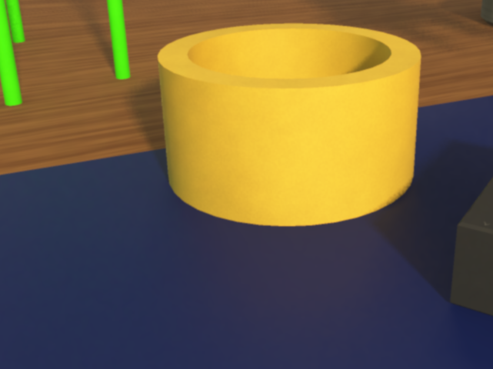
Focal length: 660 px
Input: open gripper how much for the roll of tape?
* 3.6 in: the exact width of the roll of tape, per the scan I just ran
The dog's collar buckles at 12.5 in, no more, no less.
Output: 3.6 in.
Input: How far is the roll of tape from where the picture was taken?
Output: 8.2 in.
